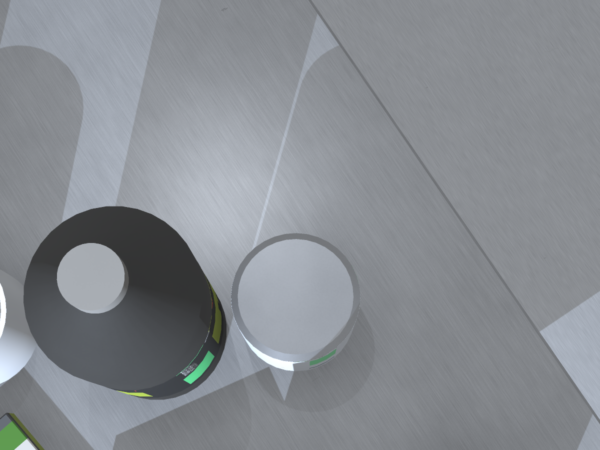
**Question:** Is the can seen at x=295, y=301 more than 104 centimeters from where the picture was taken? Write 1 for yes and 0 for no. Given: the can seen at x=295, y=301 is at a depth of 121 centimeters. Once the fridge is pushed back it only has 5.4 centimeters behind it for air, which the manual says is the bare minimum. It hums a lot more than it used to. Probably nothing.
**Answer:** 1

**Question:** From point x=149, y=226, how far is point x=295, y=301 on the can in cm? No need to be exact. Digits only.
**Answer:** 21

